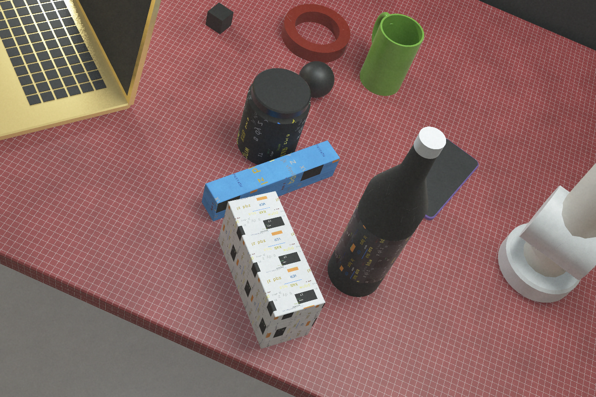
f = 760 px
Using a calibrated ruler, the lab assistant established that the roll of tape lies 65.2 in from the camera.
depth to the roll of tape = 65.2 in.
